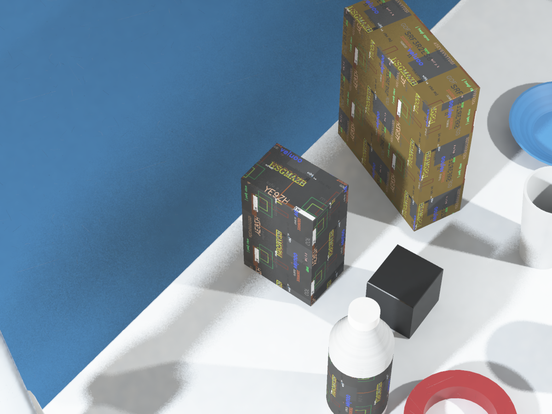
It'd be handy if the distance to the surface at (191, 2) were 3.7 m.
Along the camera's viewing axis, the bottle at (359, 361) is 1.3 m out.
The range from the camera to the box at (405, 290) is 1.44 m.
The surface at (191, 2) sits 2.76 m from the camera.
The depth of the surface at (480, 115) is 1.67 m.
